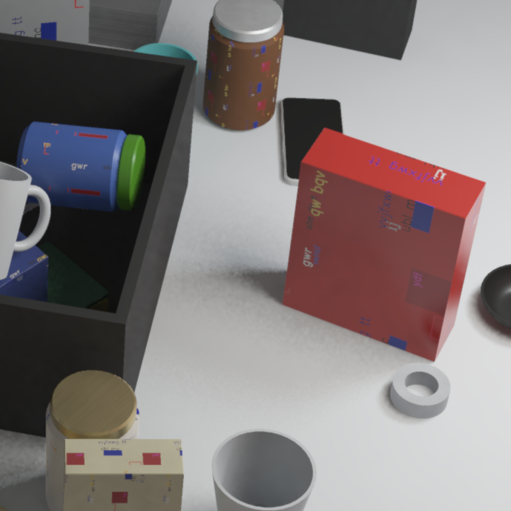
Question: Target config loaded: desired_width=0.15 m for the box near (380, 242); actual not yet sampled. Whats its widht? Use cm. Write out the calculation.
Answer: Distance from the camera ≈ 176.1 cm
Opposite edges: (294, 216), (465, 273)
Apparent size = √((465 - 294)² + (273 - 216)²) = 180 px
Focal length ≈ 1850 px
Physical size = distance from the camera · apparent size / focal length = 176.1 · 180 / 1850 = 17.1 cm
